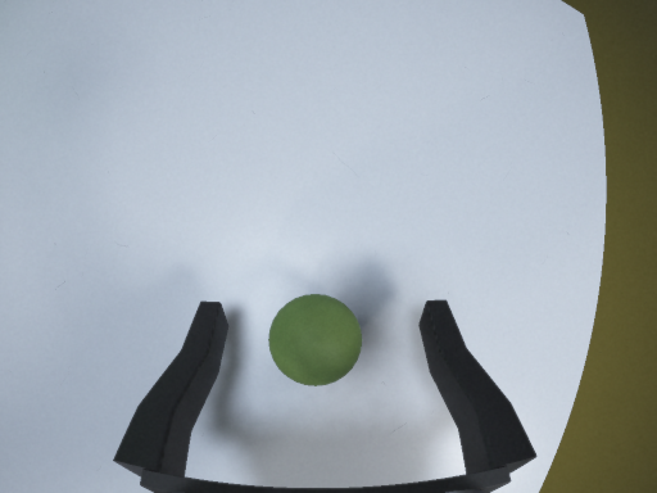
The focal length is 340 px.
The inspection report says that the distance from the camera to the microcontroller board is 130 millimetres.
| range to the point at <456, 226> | 175 millimetres |
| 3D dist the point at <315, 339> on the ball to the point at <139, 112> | 176 millimetres |
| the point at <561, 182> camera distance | 186 millimetres |
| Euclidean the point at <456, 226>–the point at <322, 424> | 125 millimetres |
